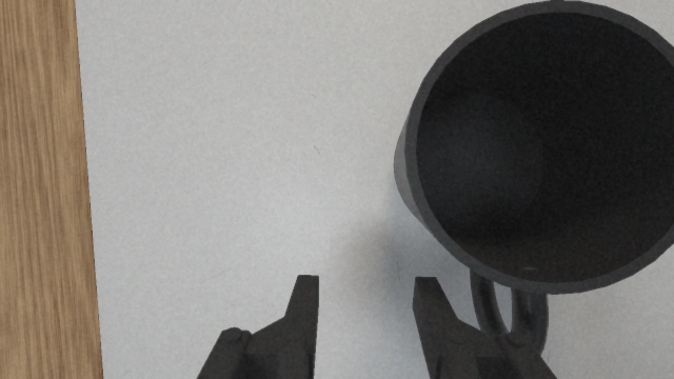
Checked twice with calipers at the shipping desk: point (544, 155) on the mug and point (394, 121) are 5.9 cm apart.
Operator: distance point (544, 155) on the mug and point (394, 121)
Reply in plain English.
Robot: It comes to 5.9 cm.
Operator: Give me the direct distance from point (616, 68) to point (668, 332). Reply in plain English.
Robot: 12.3 cm
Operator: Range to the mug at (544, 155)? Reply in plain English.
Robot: 16.2 cm from the camera.
